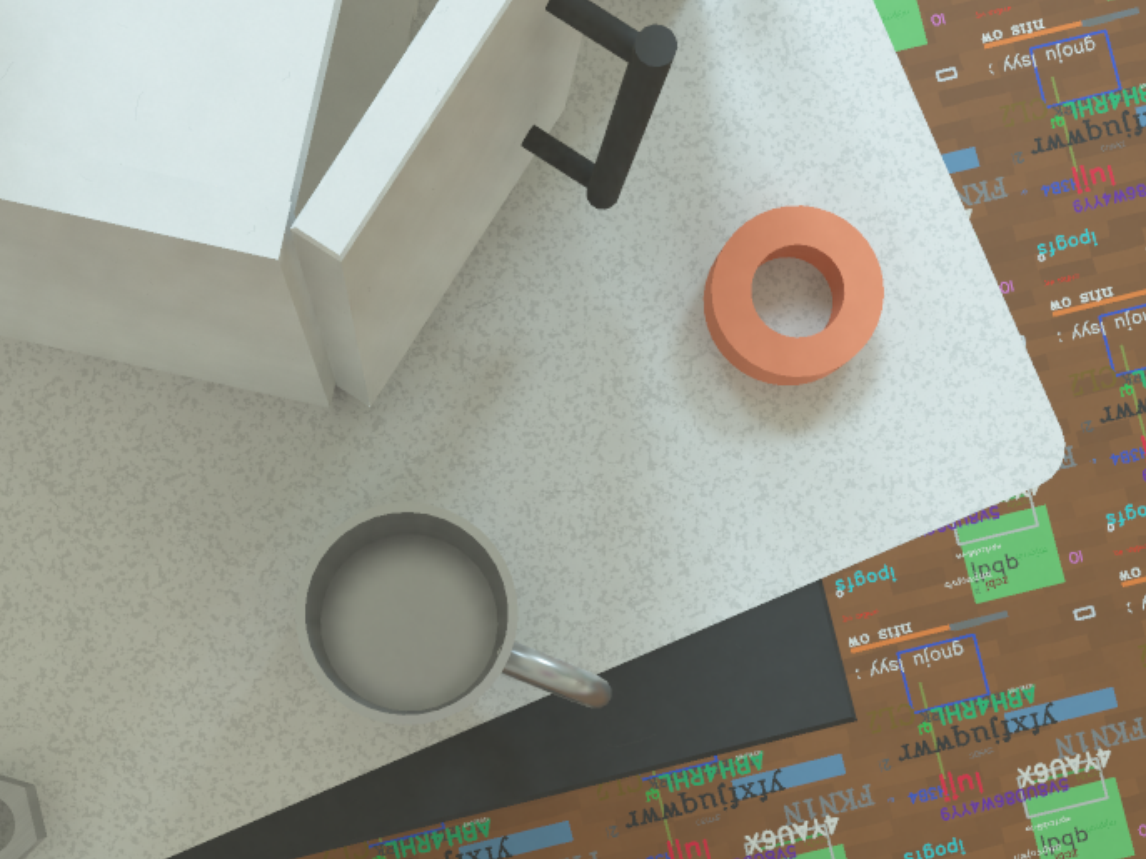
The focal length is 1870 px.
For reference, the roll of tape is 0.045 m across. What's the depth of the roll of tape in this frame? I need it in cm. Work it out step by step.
Actual size ≈ 4.5 cm (from the question)
Edges: (728, 359), (857, 230)
Apparent size = √((857 - 728)² + (359 - 230)²) = 182 px
Distance = focal length × actual size / apparent size = 1870 × 4.5 / 182 = 46.2 cm
